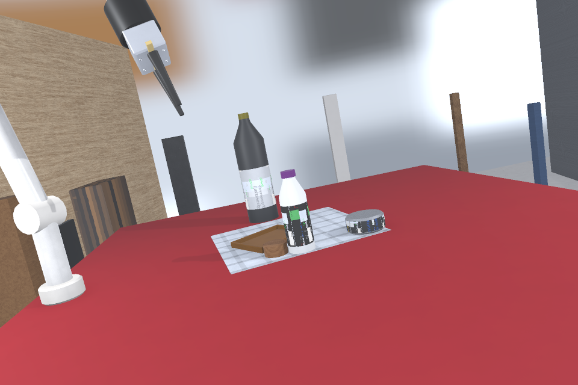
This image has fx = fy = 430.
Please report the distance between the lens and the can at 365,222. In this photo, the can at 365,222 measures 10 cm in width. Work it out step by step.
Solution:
Real size ≈ 10.0 cm, as given
Edge pixels: (346, 225), (384, 218)
Size in pixels = √((384 − 346)² + (225 − 218)²) = 39 px
Distance from the camera = focal length × real size ÷ size in pixels = 430 × 10.0 ÷ 39 = 110.3 cm
